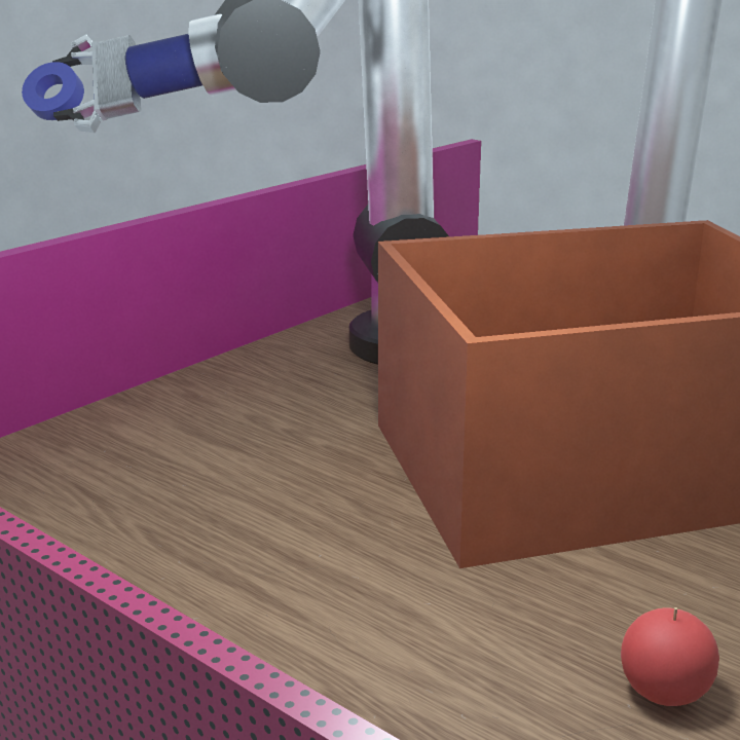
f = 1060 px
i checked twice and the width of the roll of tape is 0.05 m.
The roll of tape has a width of 0.05 m.
